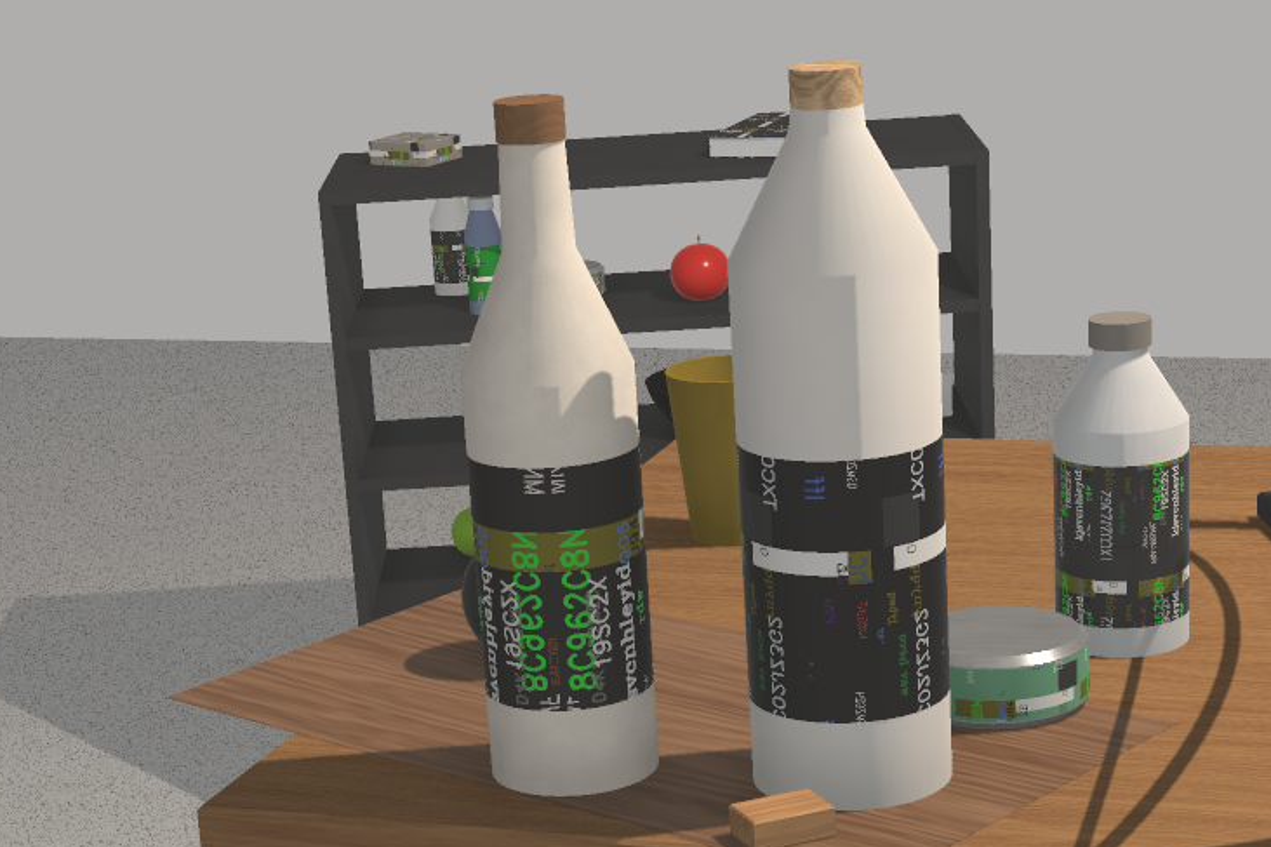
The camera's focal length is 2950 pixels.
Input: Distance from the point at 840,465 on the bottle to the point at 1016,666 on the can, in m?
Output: I get 0.17 m.
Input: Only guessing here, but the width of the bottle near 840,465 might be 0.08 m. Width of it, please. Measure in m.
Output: I'd put it at 0.09 m.
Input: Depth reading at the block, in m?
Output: Depth: 1.23 m.
